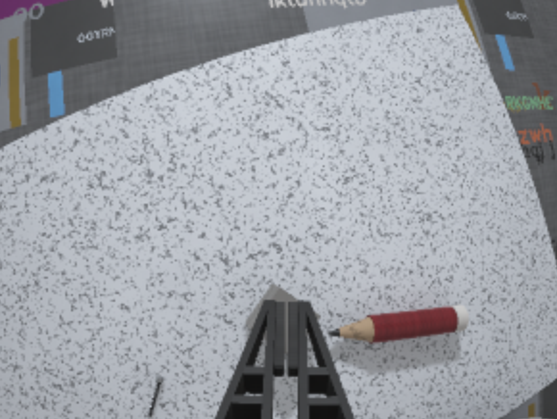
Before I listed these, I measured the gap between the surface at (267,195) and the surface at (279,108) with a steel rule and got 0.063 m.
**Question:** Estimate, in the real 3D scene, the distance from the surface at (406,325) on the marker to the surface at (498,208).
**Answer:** Straight line: 0.132 m.

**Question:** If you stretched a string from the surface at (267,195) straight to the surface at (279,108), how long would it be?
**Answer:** 0.063 m

